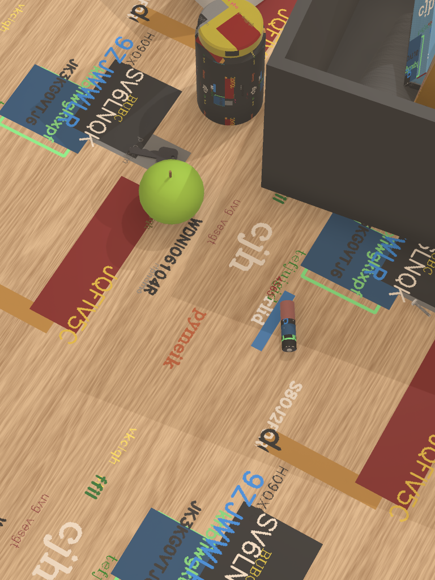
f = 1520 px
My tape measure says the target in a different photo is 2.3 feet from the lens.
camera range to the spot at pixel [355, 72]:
5.3 feet
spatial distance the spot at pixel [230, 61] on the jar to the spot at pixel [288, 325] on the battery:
0.9 feet
